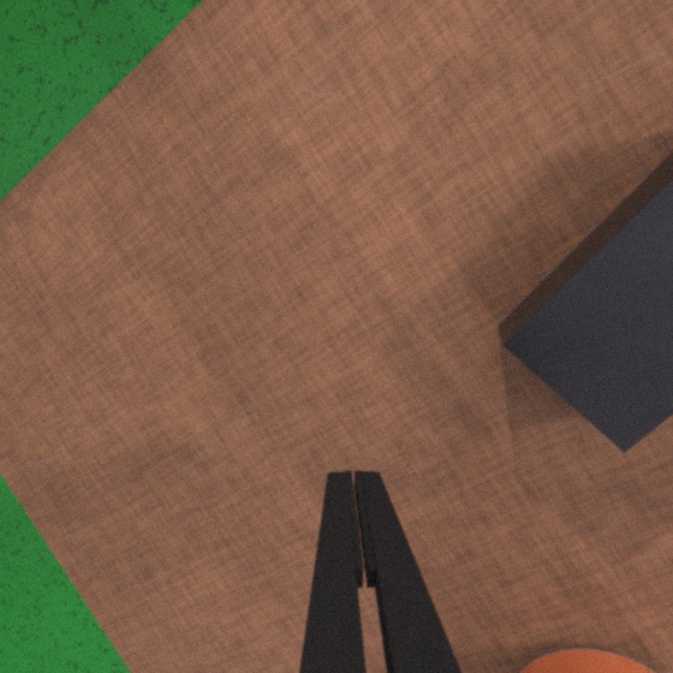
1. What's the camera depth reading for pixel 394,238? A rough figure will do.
18 cm
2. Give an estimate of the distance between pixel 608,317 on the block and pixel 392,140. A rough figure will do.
9 cm
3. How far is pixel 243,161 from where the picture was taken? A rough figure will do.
19 cm
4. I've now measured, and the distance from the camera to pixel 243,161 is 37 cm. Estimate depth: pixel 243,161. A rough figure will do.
37 cm
